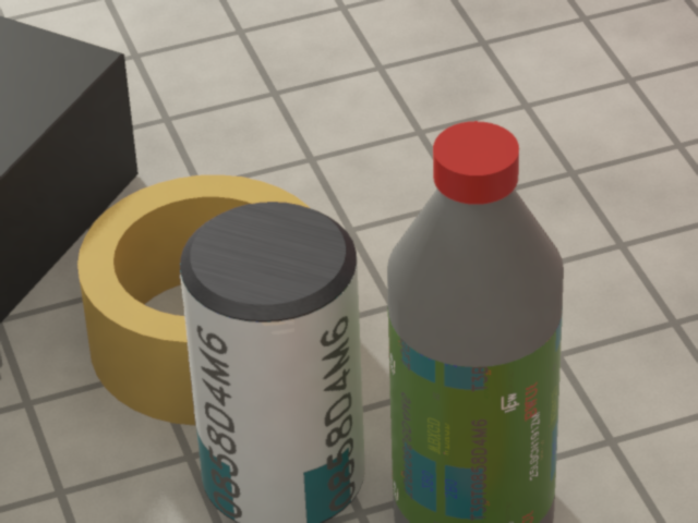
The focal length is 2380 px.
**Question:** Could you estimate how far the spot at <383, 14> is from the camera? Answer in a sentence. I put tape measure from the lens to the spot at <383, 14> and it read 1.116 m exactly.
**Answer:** The camera sees the spot at <383, 14> at a depth of 1.116 m.

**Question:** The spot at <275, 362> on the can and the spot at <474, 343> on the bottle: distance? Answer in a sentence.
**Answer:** The Euclidean distance from the spot at <275, 362> on the can to the spot at <474, 343> on the bottle measures 0.074 m.

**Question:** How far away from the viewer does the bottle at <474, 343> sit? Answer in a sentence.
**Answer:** The z-distance from the camera to the bottle at <474, 343> is 0.783 m.

